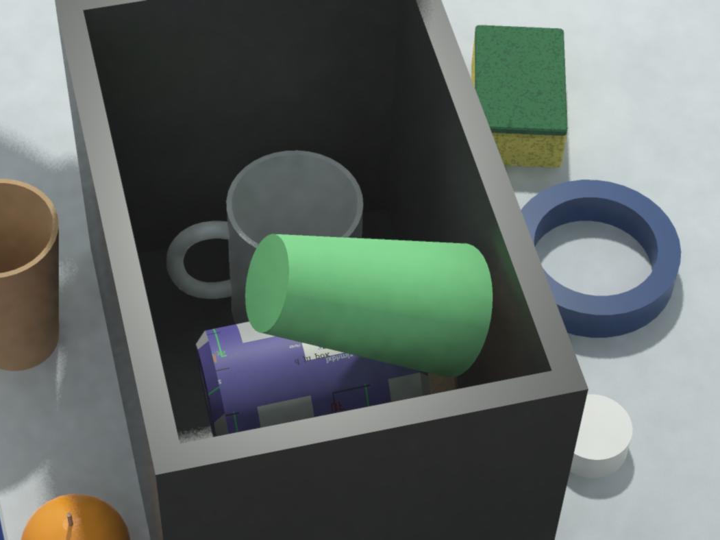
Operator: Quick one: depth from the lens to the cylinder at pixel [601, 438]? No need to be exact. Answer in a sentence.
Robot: The distance between the lens and the cylinder at pixel [601, 438] is 109 cm.
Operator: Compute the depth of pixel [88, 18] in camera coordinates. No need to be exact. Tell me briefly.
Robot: The camera sees pixel [88, 18] at a depth of 101 cm.
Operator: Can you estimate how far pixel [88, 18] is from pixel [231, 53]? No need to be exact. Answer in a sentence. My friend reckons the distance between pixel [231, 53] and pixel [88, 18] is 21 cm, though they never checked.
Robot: The vector from pixel [231, 53] to pixel [88, 18] has a length of 9 cm.
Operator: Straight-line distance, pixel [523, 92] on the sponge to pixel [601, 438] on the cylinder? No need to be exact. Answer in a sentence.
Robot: From pixel [523, 92] on the sponge to pixel [601, 438] on the cylinder it is 25 cm.
